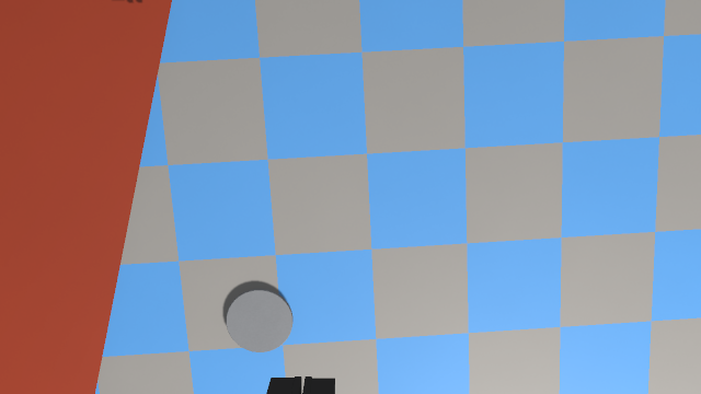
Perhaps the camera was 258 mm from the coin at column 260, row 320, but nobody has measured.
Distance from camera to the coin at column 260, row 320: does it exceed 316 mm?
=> No.
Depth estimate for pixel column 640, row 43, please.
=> It's roughly 198 mm from the lens.
